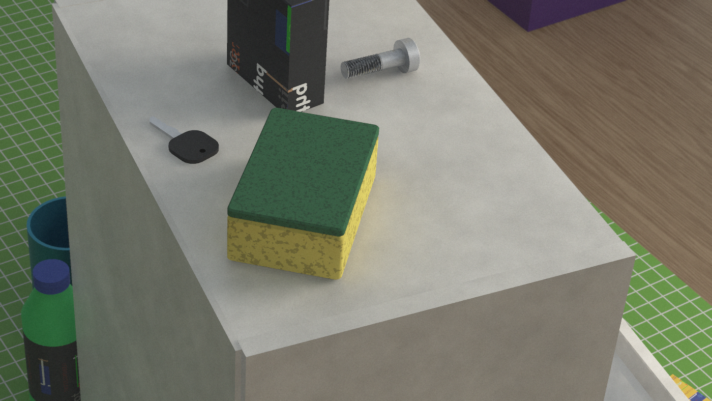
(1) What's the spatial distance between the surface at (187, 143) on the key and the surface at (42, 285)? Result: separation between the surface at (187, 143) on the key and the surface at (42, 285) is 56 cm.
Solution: 56 cm.
